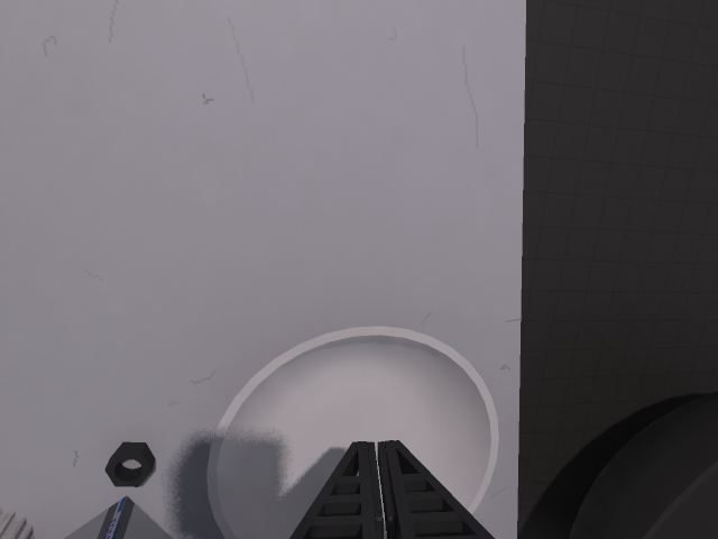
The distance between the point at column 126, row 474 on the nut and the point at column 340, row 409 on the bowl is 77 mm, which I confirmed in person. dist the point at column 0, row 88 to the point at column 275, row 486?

approx. 153 mm

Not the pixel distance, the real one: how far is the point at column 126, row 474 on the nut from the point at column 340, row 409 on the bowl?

77 mm

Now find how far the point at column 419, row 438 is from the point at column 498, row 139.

approx. 116 mm

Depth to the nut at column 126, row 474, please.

approx. 164 mm

